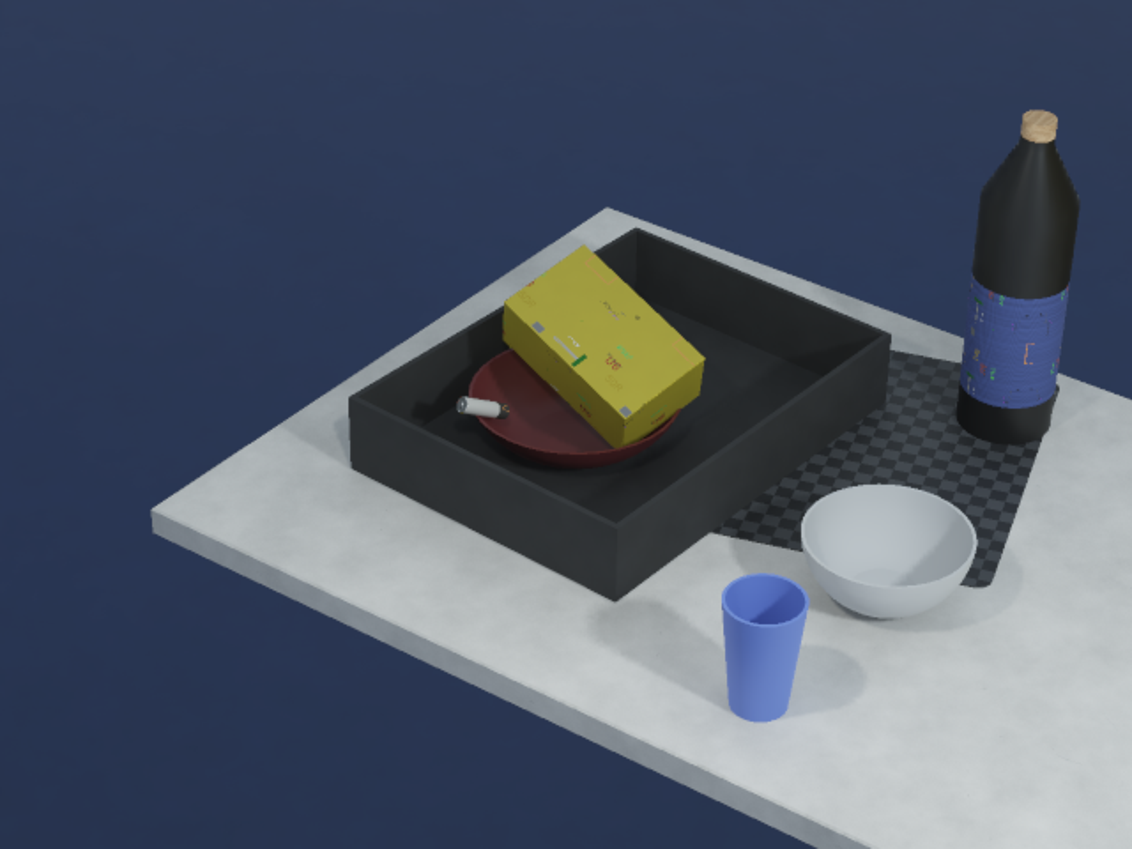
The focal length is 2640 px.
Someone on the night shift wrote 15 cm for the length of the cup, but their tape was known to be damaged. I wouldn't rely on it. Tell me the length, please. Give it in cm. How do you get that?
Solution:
Distance ~ 206.7 cm
Edge pixels: (741, 717), (770, 573)
Span in pixels = sqrt((770 - 741)**2 + (717 - 573)**2) = 147 px
Actual span = distance * span in pixels / focal length = 206.7 * 147 / 2640 = 11.5 cm
